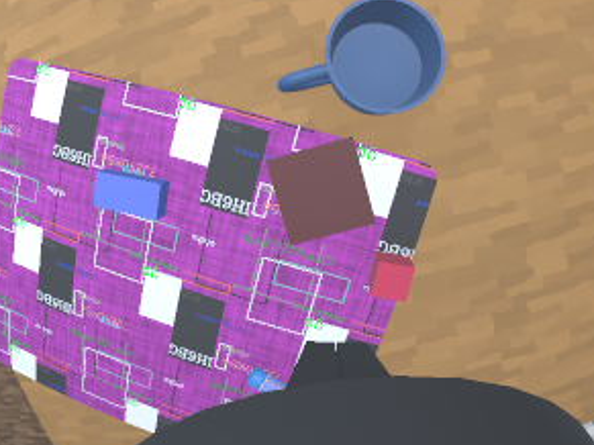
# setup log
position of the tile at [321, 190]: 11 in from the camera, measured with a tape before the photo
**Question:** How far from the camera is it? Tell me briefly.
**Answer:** Depth: 11 in.

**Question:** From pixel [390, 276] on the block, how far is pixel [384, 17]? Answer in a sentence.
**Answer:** It comes to 6 in.

